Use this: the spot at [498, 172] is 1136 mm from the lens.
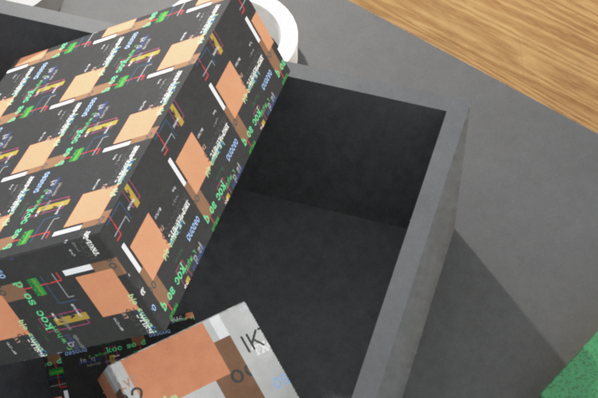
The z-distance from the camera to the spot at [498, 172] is 1136 mm.
